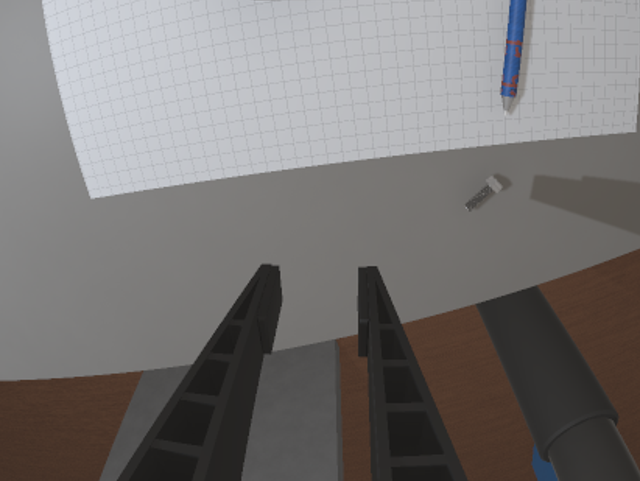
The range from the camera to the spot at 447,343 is 1440 millimetres.
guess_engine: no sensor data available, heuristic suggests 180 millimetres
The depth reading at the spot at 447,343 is 1440 millimetres.
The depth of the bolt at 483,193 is 220 millimetres.
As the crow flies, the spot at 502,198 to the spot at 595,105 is 80 millimetres.
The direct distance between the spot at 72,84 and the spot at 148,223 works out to 95 millimetres.
